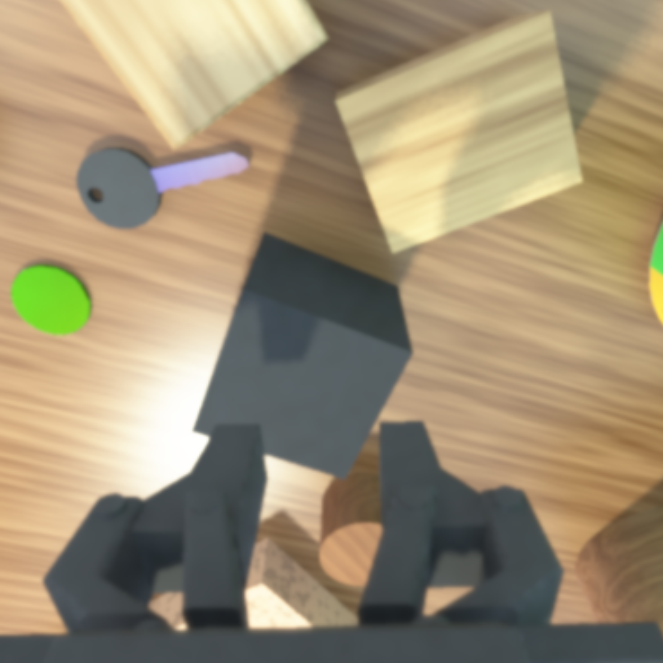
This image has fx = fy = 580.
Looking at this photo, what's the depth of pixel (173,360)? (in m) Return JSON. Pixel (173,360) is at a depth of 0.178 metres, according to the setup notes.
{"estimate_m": 0.178}

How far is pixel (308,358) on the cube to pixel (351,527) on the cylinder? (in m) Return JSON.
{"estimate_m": 0.071}

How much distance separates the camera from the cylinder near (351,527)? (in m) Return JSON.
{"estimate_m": 0.176}

